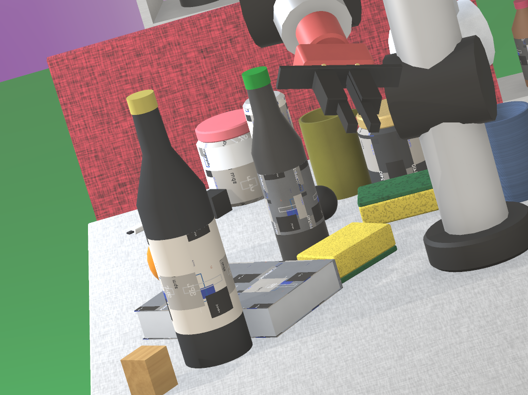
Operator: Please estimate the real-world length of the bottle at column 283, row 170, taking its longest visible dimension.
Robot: 0.22 meters
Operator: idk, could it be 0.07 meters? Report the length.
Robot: 0.22 meters
